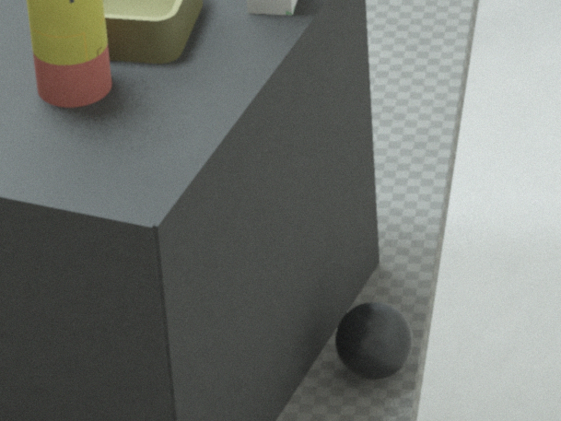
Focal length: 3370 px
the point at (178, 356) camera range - 2.63 m
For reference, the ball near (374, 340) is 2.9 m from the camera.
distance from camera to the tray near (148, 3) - 2.84 m
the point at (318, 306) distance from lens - 2.95 m
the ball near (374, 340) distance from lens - 2.9 m
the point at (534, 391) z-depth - 3.9 m
